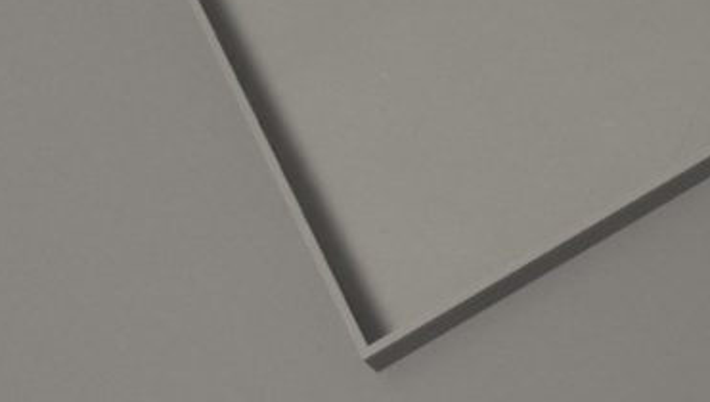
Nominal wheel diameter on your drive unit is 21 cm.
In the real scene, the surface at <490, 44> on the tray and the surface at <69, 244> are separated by 12.2 cm, point to point.
